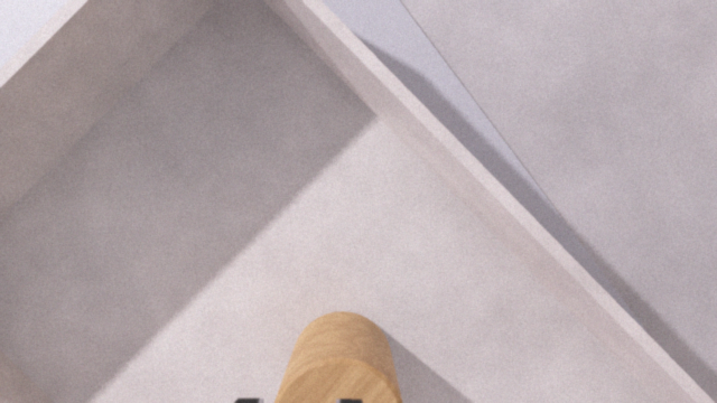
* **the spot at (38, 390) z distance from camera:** 8 inches
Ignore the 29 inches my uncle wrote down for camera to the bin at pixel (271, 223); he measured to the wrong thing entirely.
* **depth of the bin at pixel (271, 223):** 8 inches
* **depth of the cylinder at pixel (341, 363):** 6 inches
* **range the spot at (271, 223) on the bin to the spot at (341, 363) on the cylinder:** 3 inches
